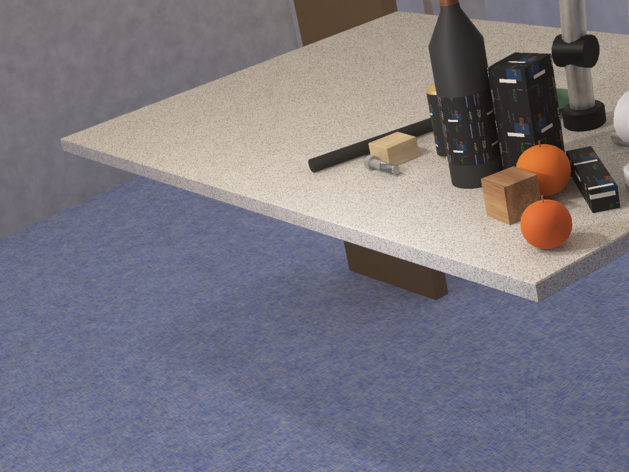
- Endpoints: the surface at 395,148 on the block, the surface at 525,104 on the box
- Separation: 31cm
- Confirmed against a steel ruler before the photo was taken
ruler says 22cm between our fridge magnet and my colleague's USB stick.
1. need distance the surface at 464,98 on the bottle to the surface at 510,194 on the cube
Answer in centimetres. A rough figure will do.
20
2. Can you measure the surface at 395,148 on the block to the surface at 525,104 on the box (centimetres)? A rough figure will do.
31
